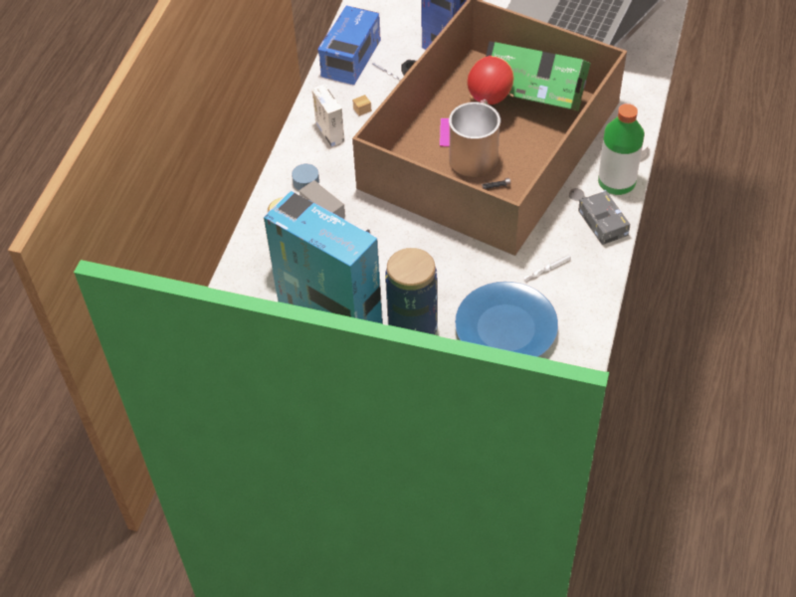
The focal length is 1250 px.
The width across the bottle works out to 0.06 metres.
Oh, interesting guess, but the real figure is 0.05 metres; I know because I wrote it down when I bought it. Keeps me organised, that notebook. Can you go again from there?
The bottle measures 0.05 metres across.
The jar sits 1.42 metres from the camera.
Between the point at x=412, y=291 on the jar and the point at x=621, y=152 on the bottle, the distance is 0.36 metres.
